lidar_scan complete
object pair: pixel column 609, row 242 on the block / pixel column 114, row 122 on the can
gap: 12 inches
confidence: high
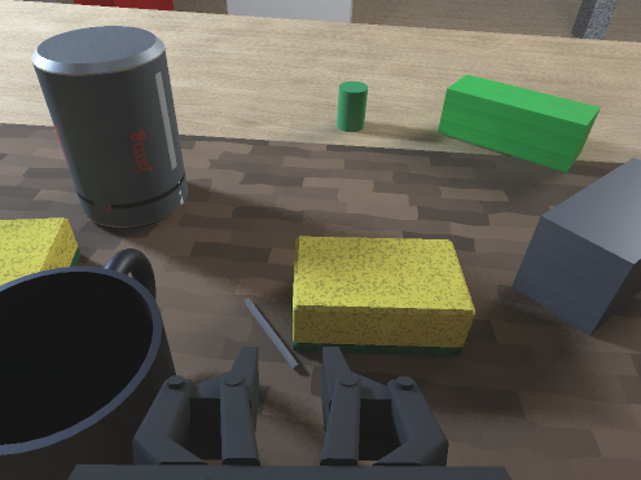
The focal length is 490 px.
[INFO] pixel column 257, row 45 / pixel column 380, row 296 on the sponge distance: 21.7 inches
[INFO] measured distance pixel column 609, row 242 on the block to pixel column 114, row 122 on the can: 12 inches
